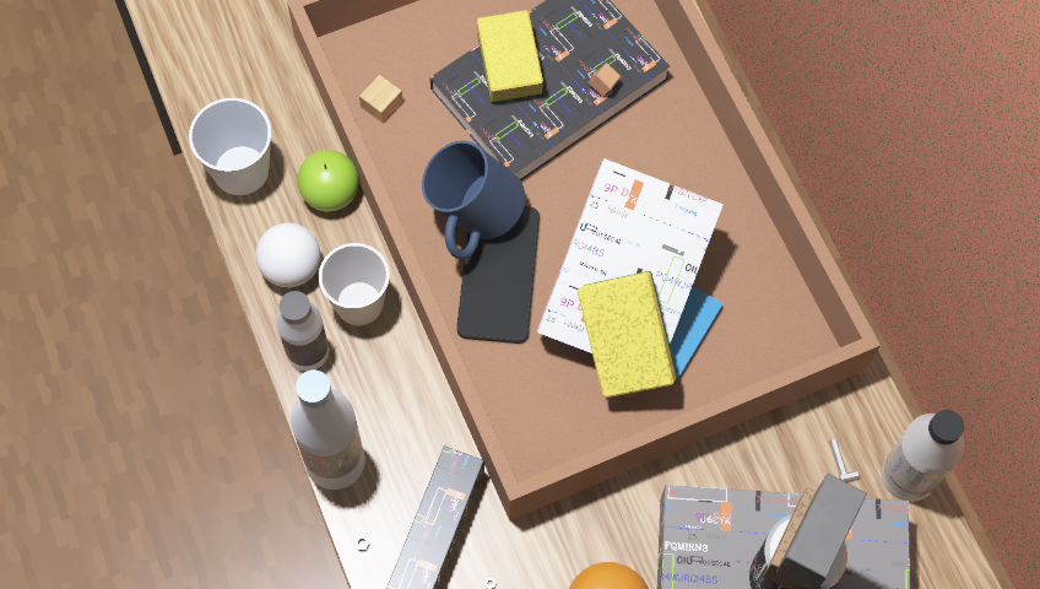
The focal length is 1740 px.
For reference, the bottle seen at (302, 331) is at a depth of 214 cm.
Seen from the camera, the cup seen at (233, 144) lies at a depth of 236 cm.
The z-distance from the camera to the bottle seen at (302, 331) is 214 cm.
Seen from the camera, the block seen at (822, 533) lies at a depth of 183 cm.
